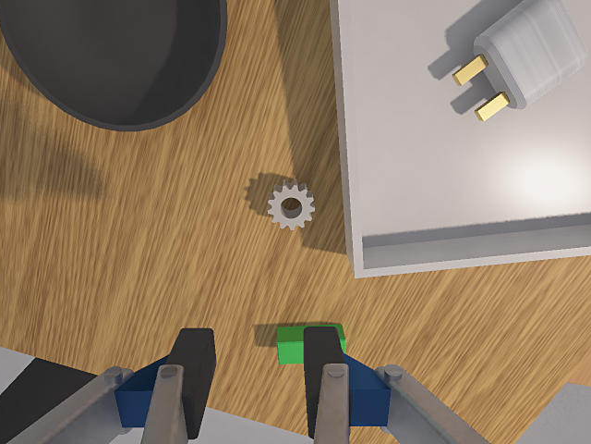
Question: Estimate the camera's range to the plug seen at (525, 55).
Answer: 0.168 metres

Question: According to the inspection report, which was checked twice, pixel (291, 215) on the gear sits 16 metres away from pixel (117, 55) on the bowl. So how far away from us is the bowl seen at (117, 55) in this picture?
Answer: 0.18 metres

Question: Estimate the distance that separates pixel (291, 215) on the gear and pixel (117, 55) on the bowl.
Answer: I think there's been a mix-up: it looks like 0.123 metres, not 16 metres.

